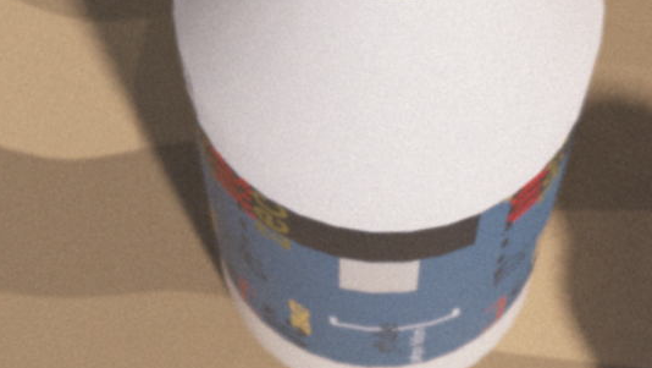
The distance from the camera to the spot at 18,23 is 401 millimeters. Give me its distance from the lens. 401 millimeters.
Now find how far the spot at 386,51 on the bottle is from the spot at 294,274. 73 millimeters.
